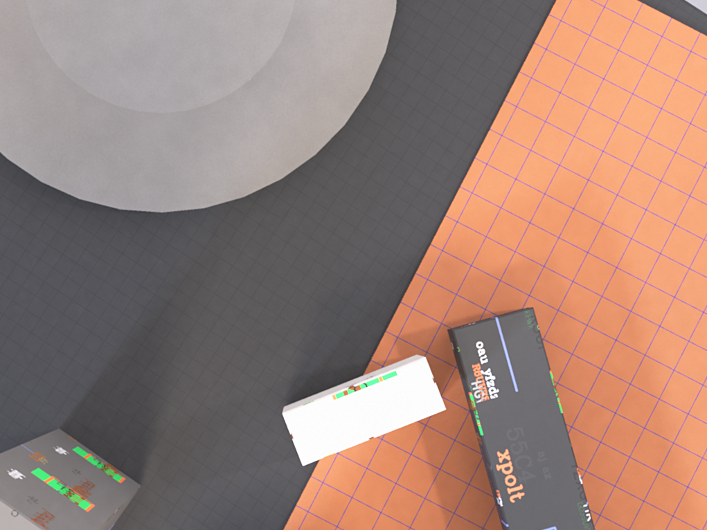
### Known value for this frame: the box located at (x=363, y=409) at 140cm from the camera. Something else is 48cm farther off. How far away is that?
188cm

